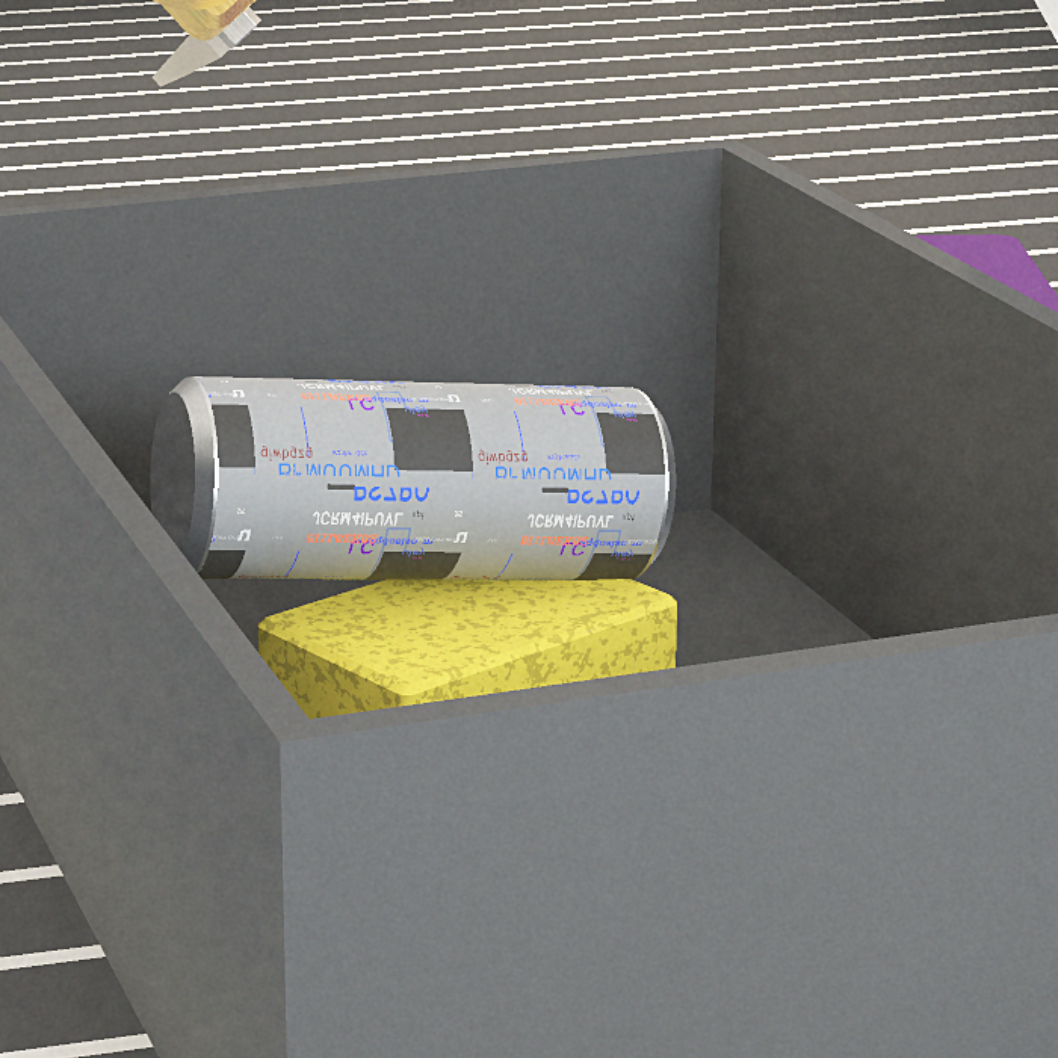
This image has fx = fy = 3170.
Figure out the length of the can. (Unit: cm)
14 cm

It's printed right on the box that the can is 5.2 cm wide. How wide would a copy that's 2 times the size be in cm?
10.4 cm

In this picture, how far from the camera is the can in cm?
82.3 cm

